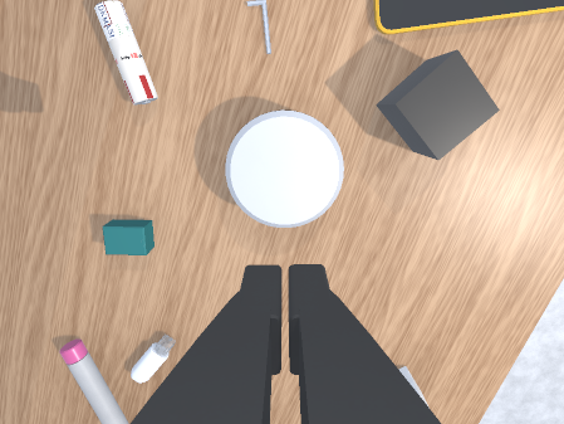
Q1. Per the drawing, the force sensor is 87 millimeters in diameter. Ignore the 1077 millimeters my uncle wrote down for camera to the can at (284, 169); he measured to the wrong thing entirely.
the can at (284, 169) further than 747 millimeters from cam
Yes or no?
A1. No

